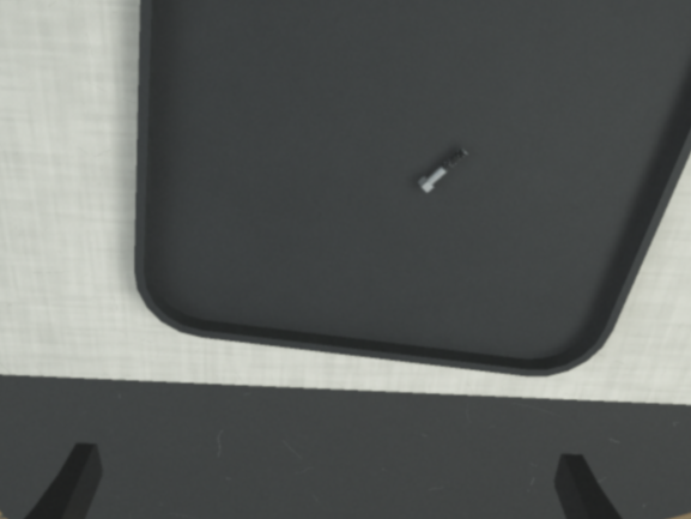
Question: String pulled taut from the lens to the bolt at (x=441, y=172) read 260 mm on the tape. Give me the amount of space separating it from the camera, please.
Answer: 260 mm.

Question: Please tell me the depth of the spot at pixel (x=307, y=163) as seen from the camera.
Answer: That's 260 mm.

